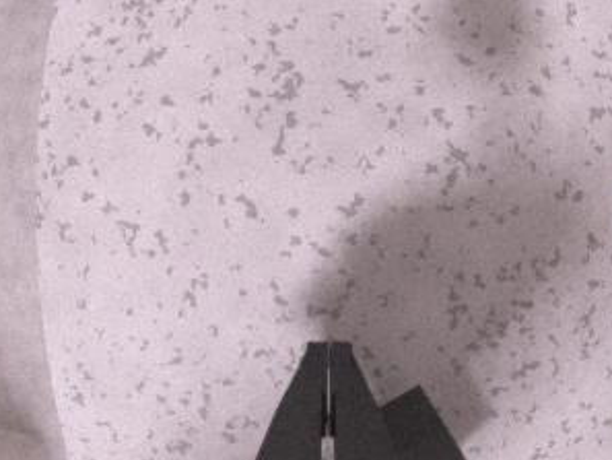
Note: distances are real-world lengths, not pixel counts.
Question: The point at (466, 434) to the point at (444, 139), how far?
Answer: About 0.132 metres

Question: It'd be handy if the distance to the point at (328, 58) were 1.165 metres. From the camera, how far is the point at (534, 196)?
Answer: About 0.168 metres

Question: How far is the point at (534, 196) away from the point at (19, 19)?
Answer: About 1.309 metres

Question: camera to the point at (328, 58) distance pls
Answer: About 0.168 metres

